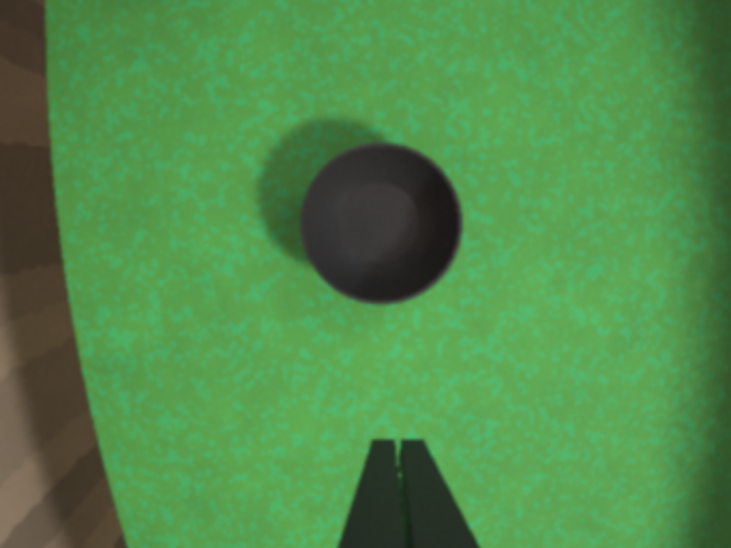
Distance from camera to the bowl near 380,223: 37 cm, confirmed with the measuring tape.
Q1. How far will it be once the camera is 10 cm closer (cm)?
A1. 27 cm

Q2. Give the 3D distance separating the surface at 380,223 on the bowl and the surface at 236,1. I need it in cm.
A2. 17.9 cm

